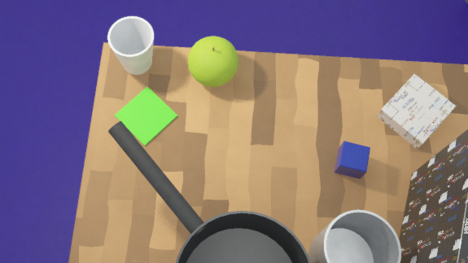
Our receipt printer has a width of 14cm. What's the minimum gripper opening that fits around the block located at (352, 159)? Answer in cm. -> approx. 4.2cm
